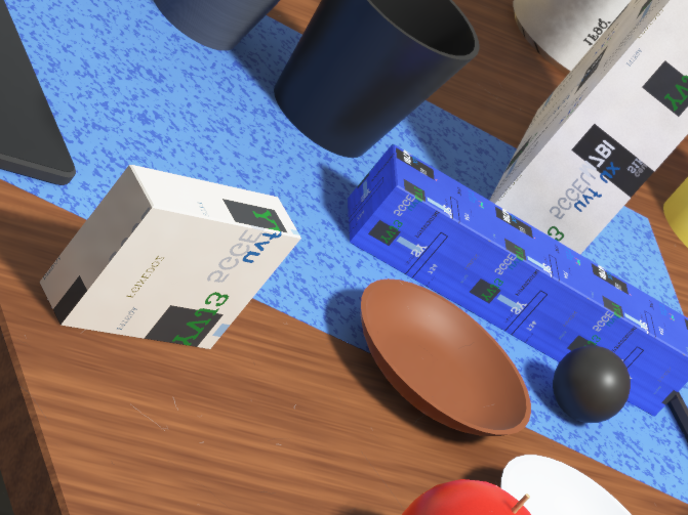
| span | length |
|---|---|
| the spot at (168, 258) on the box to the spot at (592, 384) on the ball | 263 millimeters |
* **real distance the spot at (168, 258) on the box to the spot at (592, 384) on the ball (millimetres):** 263
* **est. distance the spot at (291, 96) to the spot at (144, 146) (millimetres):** 125
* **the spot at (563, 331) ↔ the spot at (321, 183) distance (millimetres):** 133
